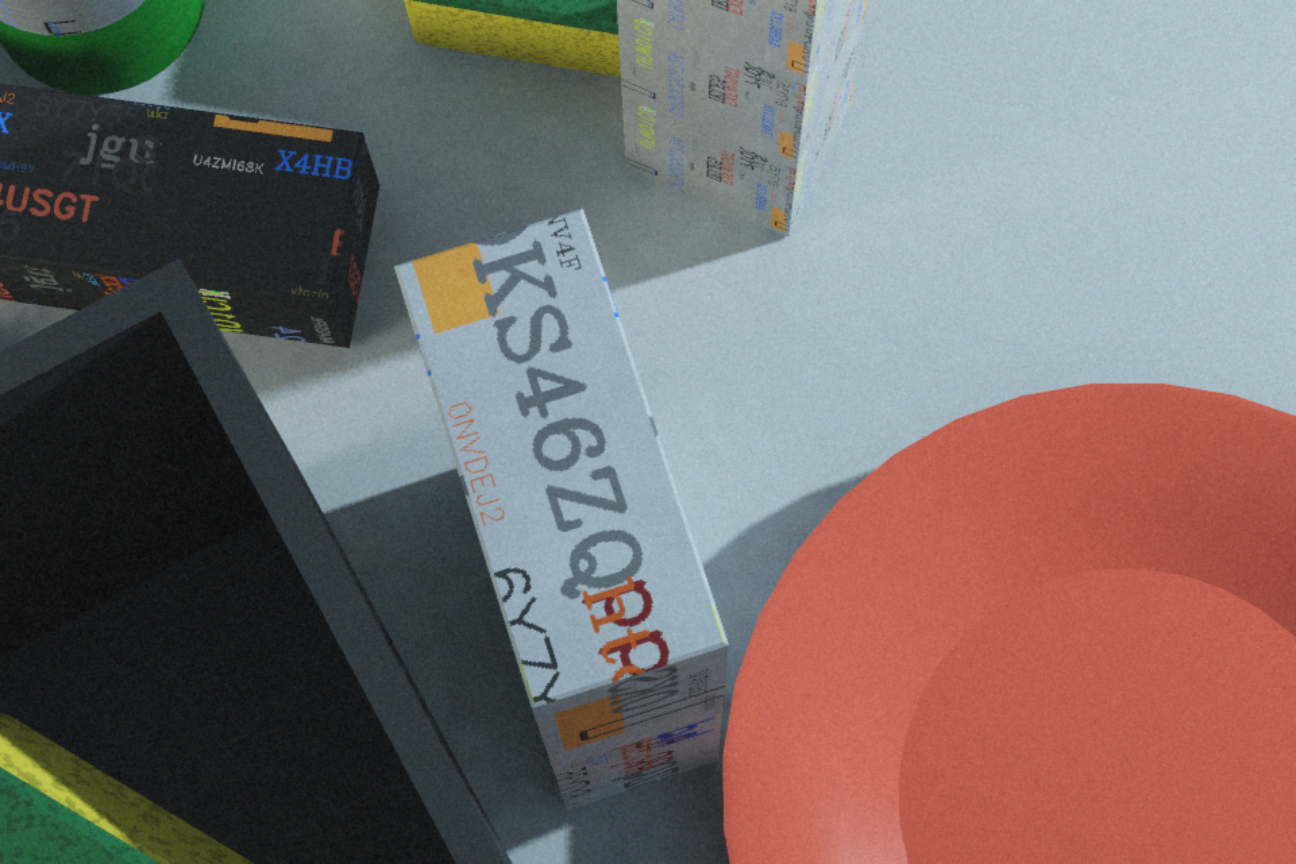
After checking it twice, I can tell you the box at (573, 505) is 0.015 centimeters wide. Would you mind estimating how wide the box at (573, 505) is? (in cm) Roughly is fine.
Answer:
0.015 centimeters can't be right. It looks like about 4 centimeters.
